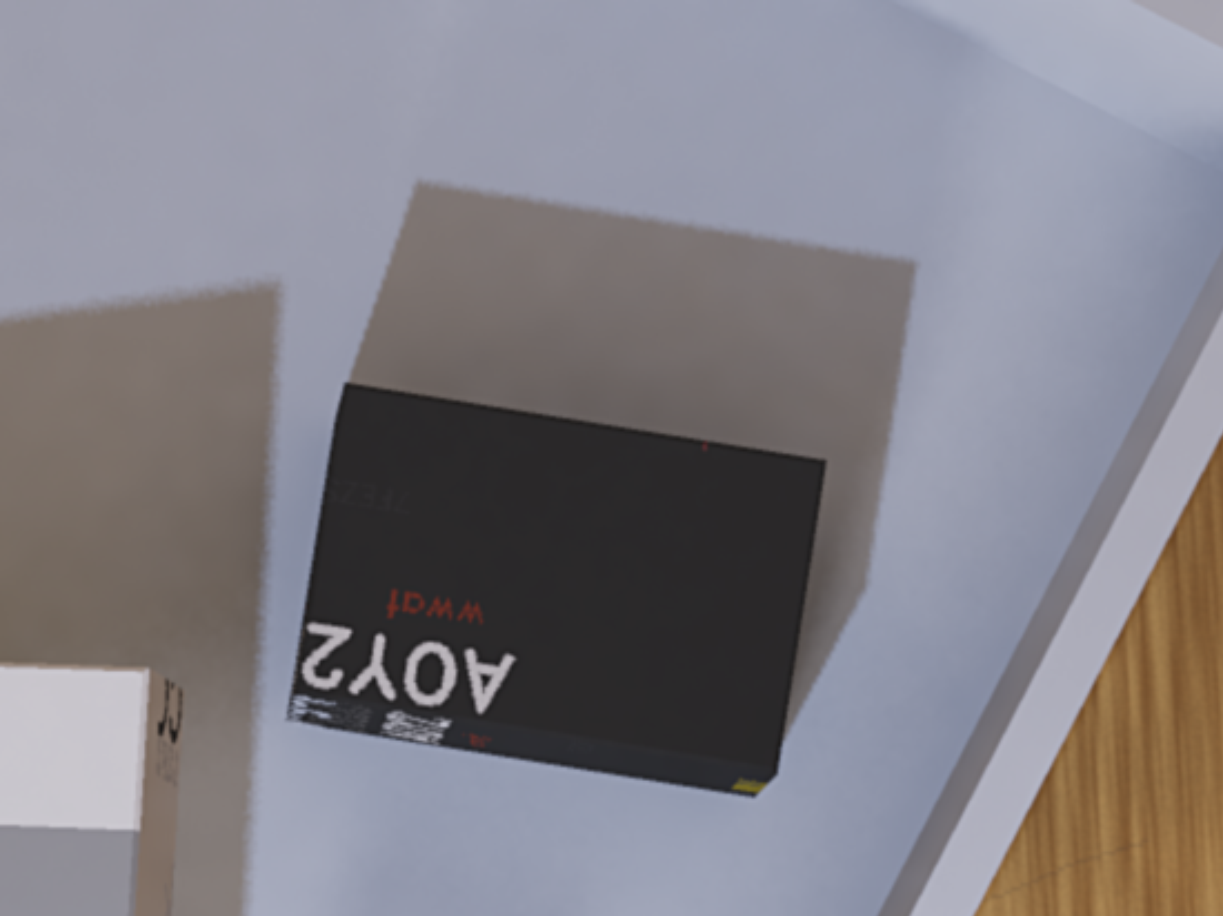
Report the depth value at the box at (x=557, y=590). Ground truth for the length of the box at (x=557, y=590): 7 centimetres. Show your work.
Real size = 7.0 cm (from the question)
Edges: (315, 552), (798, 630)
Apparent size = √((798 − 315)² + (630 − 552)²) = 489 px
Focal length ≈ 7610 px
Depth = focal length × real size / apparent size = 7610 × 7.0 / 489 = 108.9 cm
